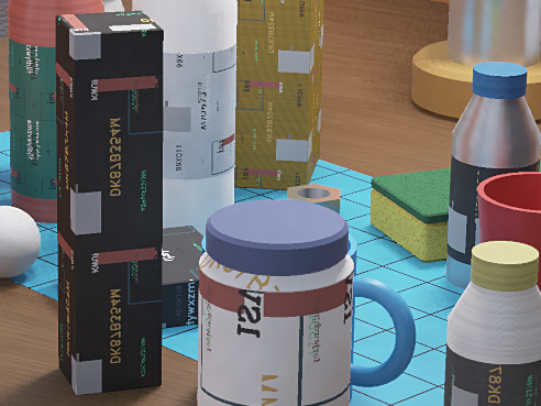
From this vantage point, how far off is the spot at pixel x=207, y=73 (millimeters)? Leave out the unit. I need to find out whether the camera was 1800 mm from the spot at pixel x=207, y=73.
1292
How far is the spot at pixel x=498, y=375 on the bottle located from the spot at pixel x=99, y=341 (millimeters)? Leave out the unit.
216
